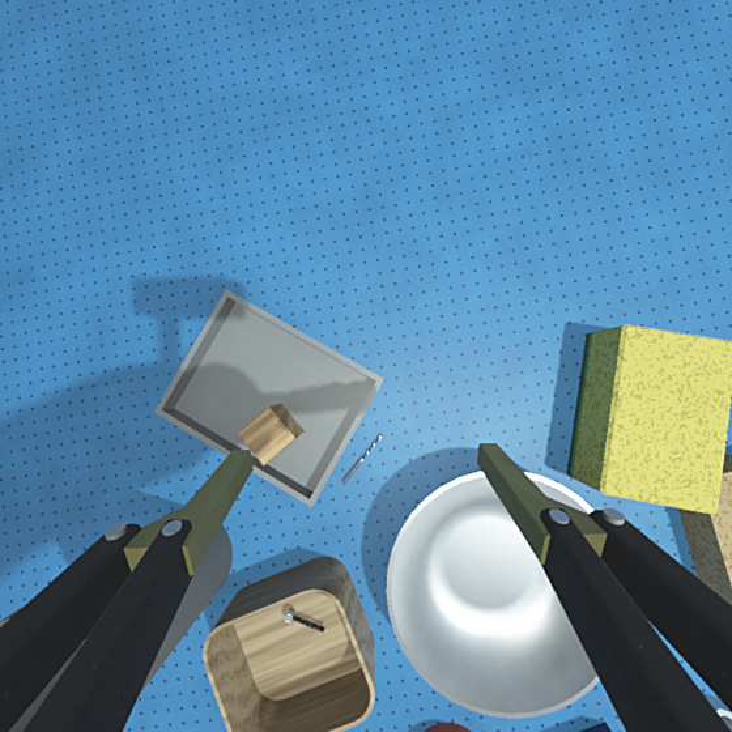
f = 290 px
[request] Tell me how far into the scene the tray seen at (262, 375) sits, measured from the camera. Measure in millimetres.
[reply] 230 mm
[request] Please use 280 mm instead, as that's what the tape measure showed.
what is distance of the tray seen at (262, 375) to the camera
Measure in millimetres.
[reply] 280 mm
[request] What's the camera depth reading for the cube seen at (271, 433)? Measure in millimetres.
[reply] 241 mm
